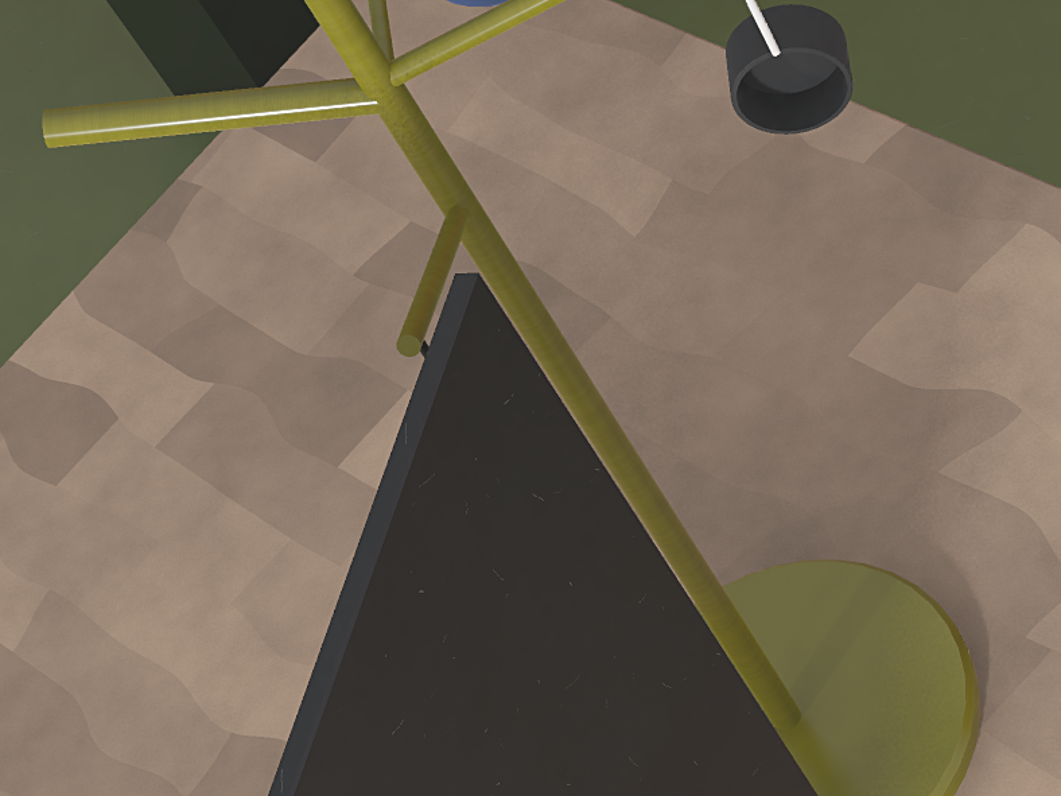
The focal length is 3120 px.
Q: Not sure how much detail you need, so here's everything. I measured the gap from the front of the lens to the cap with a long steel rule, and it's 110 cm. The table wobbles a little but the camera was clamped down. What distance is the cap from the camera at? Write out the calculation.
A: Distance ≈ 110.0 cm (from the question)
Answer: 110.0 cm
